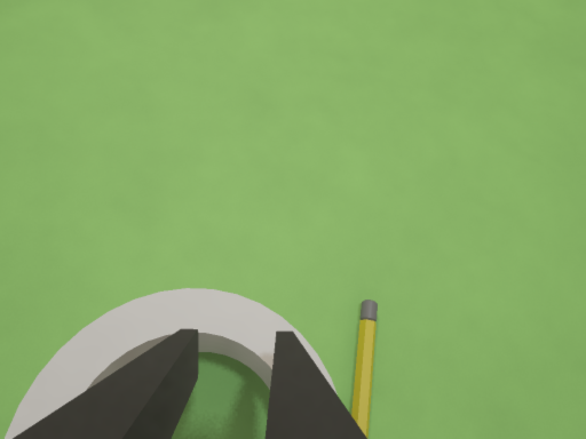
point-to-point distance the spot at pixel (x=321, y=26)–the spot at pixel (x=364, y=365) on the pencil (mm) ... 235
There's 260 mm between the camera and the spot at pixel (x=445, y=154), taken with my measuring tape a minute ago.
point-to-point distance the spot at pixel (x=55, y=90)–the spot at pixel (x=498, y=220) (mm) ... 275
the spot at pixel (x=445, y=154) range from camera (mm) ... 260
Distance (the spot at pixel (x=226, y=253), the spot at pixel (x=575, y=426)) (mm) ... 190
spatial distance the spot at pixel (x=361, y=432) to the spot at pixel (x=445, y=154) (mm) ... 223
